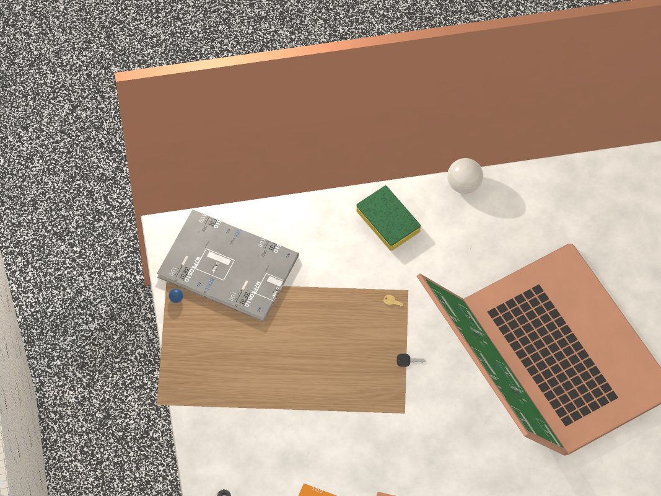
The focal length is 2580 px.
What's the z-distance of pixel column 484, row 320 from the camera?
about 4.67 m

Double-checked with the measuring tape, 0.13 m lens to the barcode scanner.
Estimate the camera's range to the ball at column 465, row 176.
about 4.75 m

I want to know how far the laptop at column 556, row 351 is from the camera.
about 4.64 m

